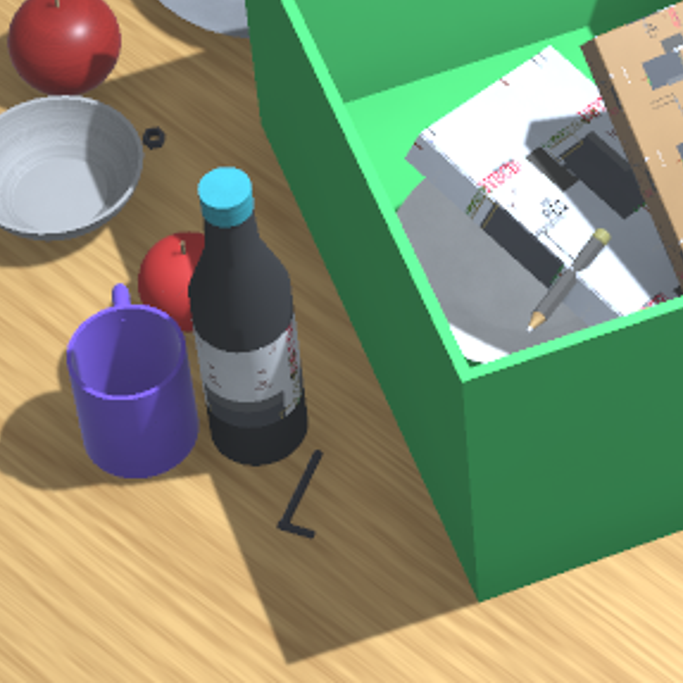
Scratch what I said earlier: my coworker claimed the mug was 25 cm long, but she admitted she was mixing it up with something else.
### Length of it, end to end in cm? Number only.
11

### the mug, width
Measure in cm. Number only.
7

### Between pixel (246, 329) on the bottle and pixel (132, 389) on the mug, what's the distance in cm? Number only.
17

